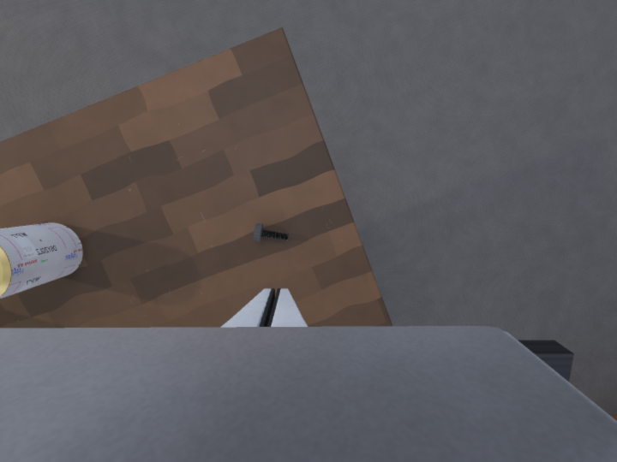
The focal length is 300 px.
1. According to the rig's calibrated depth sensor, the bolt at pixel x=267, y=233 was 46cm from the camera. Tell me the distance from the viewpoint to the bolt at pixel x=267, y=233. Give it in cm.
46 cm
